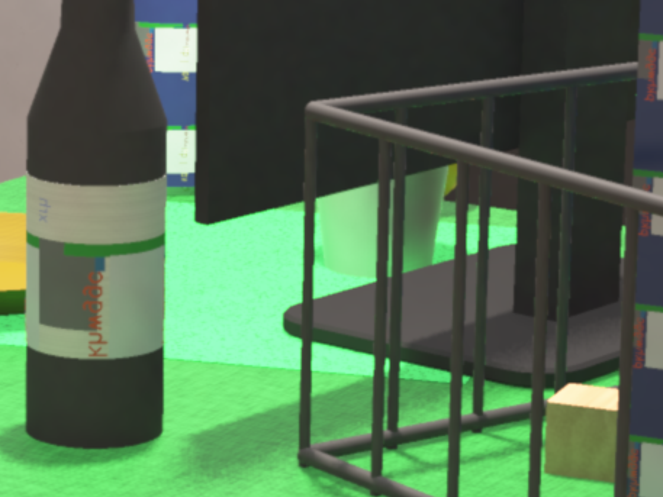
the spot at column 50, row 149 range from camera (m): 1.49
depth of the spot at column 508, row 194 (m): 4.07
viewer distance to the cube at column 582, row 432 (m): 1.48
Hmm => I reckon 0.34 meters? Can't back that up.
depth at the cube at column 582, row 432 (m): 1.48
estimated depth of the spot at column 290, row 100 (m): 1.56
